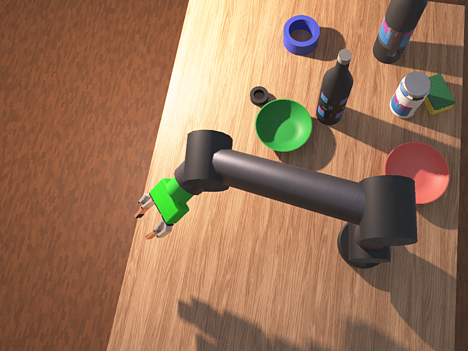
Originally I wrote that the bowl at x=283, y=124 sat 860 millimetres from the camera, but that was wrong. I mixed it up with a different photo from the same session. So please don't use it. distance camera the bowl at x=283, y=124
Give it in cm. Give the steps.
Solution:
Actual size ≈ 15.7 cm
Edge pixels: (255, 125), (311, 125)
Size in the image = 311 - 255 = 56 px
Focal length ≈ 440 px
Depth = focal length × actual size / size in the image = 440 × 15.7 / 56 = 123.4 cm
